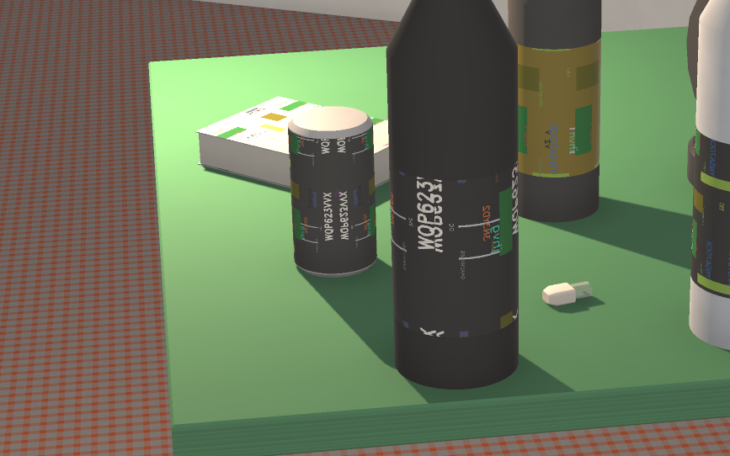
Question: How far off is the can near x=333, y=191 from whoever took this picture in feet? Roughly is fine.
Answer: approximately 5 feet

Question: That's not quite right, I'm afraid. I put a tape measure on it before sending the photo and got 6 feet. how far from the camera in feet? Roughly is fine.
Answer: 6 feet

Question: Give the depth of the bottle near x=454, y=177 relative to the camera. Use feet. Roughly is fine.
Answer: approximately 5 feet

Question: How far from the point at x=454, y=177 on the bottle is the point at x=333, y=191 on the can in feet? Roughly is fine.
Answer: approximately 1 foot

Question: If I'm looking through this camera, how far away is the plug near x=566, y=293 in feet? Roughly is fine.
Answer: approximately 6 feet

